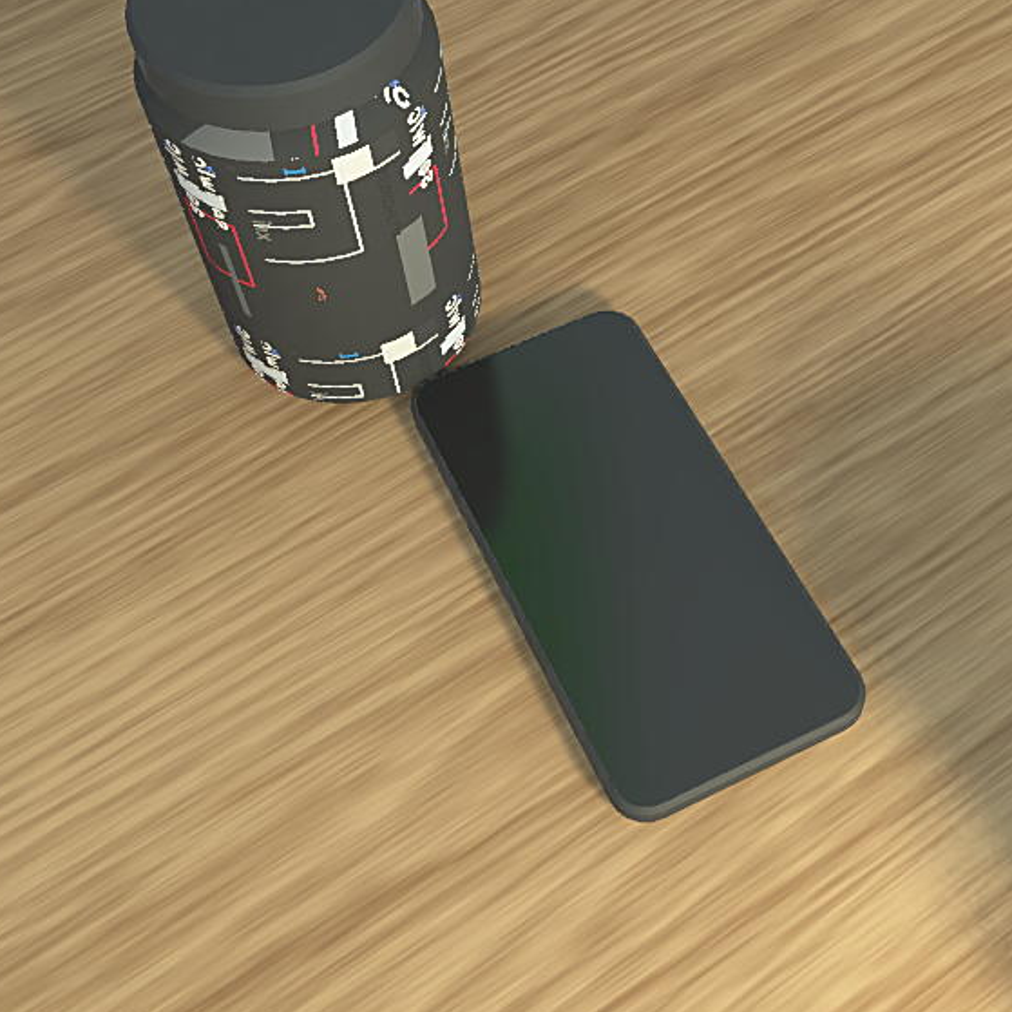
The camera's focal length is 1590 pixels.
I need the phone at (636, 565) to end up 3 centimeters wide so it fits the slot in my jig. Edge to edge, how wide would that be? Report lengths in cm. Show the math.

Depth ≈ 44.8 cm
Endpoints: (514, 618), (746, 498)
Apparent span = sqrt((746 - 514)^2 + (618 - 498)^2) = 261 px
True span = depth * apparent span / focal length = 44.8 * 261 / 1590 = 7.4 cm
